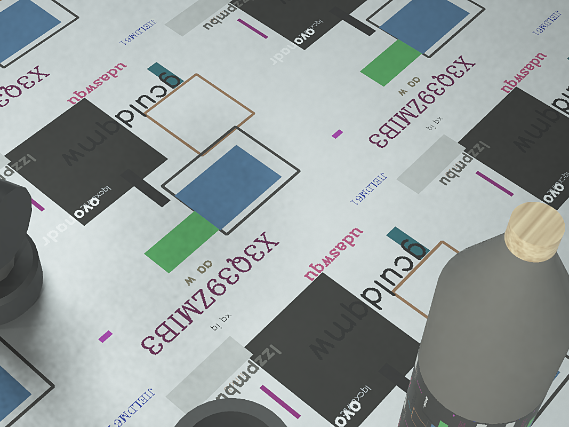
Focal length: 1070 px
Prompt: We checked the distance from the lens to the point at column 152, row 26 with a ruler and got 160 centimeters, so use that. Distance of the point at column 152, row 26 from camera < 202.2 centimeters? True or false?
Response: true

